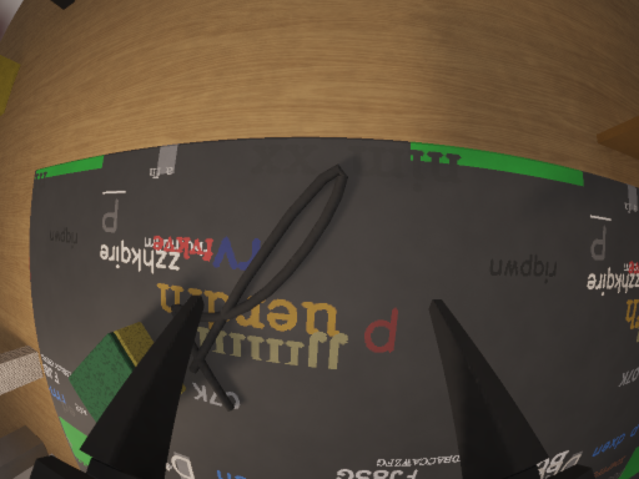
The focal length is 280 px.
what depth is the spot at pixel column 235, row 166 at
about 17.2 cm

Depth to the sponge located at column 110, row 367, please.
about 14.5 cm

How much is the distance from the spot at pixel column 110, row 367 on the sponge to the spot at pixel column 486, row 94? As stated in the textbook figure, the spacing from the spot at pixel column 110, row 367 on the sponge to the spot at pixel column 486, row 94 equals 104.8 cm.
104.8 cm

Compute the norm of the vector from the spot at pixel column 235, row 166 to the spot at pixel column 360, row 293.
about 11.1 cm

